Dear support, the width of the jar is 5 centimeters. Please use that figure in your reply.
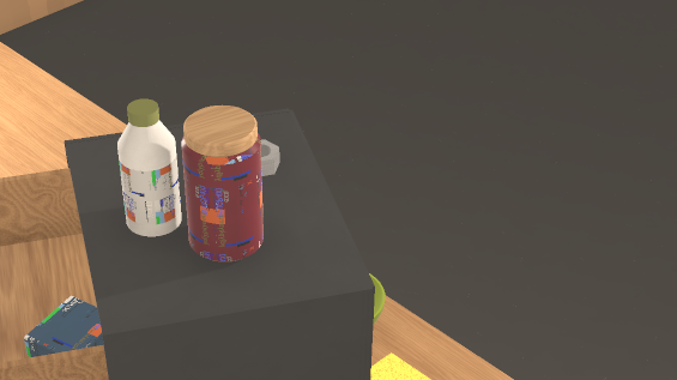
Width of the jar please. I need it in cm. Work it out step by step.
Physical size = 5.0 cm (from the question)
So the width is 5.0 cm.
